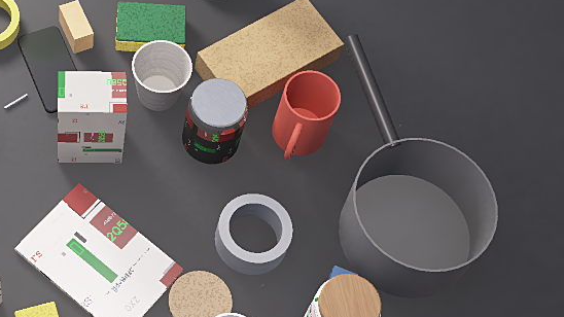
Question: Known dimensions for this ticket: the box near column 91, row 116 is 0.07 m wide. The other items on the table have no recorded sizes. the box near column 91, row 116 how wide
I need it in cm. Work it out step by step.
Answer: Real size ≈ 7.0 cm (as stated)
There's nothing to calculate: the width is 7.0 cm.
